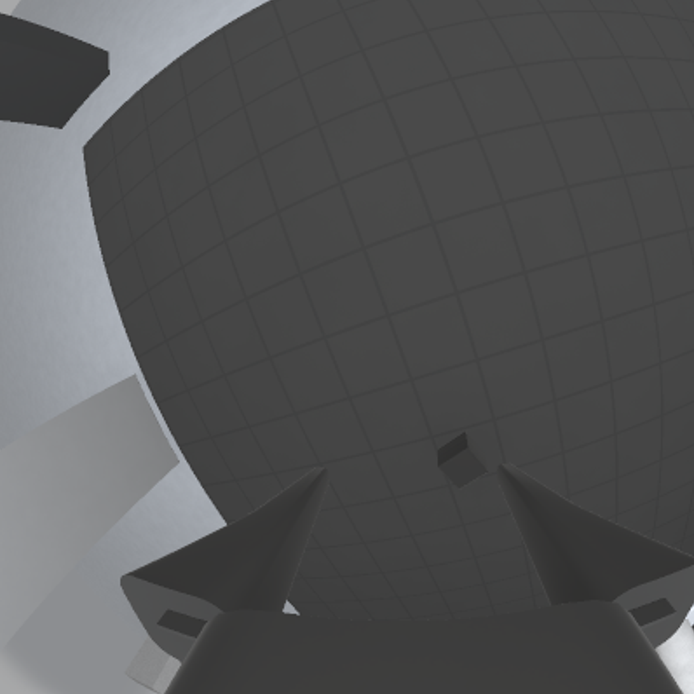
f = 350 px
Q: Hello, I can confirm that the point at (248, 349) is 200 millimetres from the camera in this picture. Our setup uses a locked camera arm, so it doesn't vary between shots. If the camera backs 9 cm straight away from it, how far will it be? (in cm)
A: 29 cm
